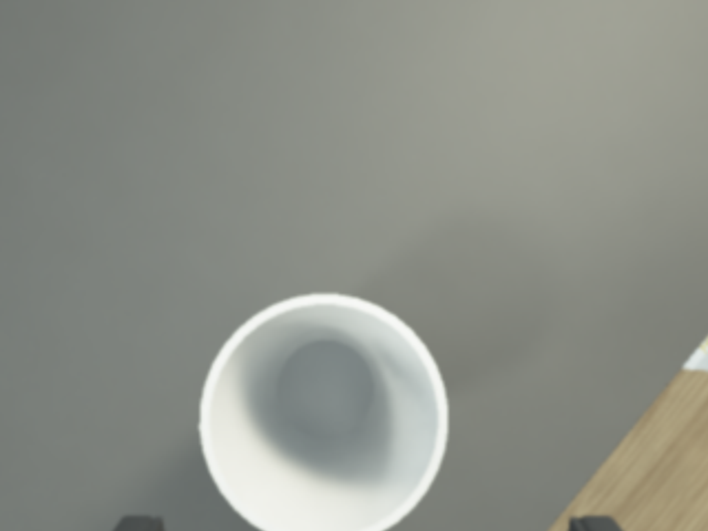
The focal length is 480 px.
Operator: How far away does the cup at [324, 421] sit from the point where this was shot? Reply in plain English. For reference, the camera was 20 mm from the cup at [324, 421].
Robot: 20 mm can't be right. It looks like about 270 mm.
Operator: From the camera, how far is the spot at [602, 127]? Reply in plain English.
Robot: I'd say 313 mm.
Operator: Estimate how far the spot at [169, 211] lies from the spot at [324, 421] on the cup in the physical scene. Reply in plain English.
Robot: I get 156 mm.
